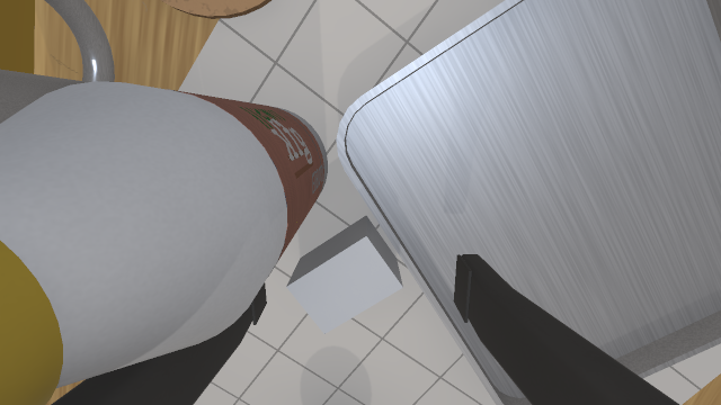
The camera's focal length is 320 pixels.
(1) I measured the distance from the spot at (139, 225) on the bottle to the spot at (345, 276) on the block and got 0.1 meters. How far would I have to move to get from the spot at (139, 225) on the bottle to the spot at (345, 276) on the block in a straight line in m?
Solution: 0.1 metres
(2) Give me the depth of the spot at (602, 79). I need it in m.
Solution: 0.14 metres
